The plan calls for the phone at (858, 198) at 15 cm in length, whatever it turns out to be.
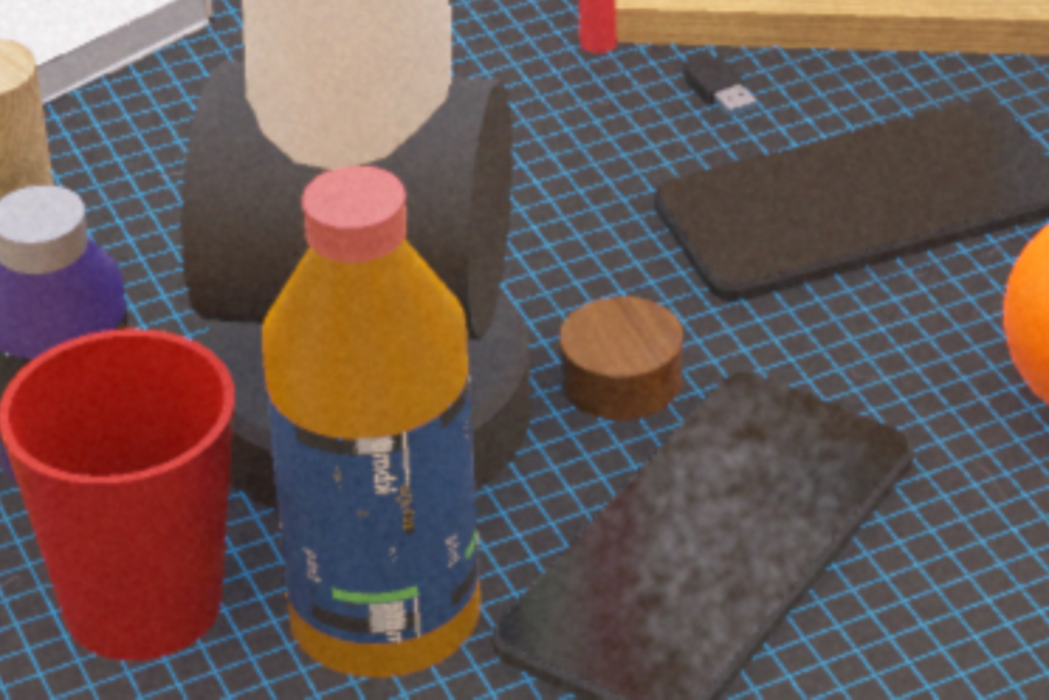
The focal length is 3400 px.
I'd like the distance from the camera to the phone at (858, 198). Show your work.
Physical span ≈ 14.8 cm
Opposite edges: (679, 246), (1039, 152)
Span in pixels = √((1039 − 679)² + (246 − 152)²) = 372 px
Depth = focal length × physical span ÷ span in pixels = 3400 × 14.8 ÷ 372 = 135.3 cm
